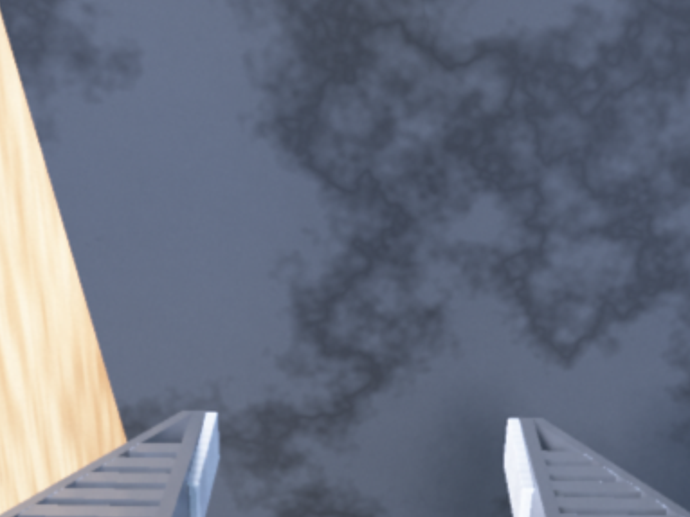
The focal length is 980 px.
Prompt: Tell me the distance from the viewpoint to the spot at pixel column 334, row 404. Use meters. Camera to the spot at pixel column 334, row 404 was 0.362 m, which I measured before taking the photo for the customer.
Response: The camera is 0.362 m from the spot at pixel column 334, row 404.

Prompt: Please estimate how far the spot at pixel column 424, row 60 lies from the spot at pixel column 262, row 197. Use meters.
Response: It comes to 0.071 m.

